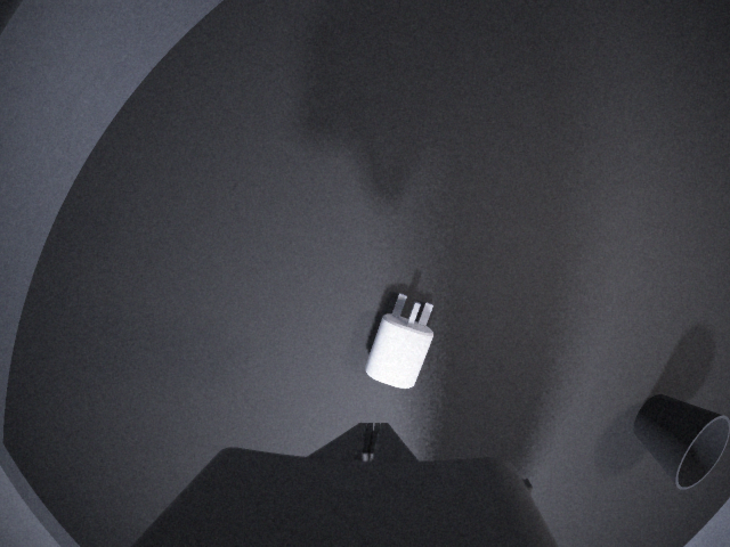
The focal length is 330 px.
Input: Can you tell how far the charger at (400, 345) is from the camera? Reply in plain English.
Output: About 0.235 meters from the camera.
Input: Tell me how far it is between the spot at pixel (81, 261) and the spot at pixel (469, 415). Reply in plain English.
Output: roughly 0.461 meters
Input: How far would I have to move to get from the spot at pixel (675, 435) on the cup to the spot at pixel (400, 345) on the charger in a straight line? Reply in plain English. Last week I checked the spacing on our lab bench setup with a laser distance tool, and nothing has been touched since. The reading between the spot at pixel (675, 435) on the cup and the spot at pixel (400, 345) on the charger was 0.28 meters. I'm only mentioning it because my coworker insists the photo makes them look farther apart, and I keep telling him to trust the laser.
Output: Based on your figure, 0.28 meters.
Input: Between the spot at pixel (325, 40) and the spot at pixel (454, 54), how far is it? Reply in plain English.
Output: It comes to 0.121 meters.
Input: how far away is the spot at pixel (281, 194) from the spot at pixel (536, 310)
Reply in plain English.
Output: Straight line: 0.241 meters.
